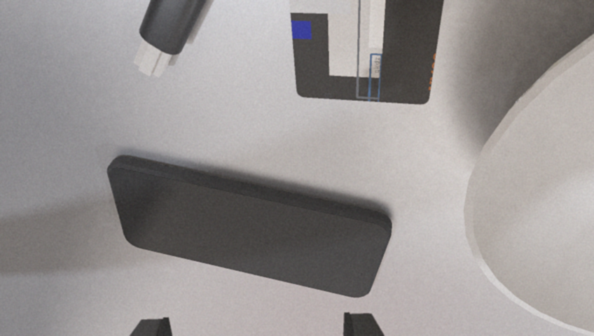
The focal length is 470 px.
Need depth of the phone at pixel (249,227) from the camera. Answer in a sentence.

The range from the camera to the phone at pixel (249,227) is 25.5 cm.

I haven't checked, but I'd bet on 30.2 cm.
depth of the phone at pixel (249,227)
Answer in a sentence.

The range from the camera to the phone at pixel (249,227) is 25.5 cm.

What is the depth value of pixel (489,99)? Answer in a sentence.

The scene depth at pixel (489,99) is 18.3 cm.

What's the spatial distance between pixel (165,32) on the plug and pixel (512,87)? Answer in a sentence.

Pixel (165,32) on the plug and pixel (512,87) are 13.2 cm apart.

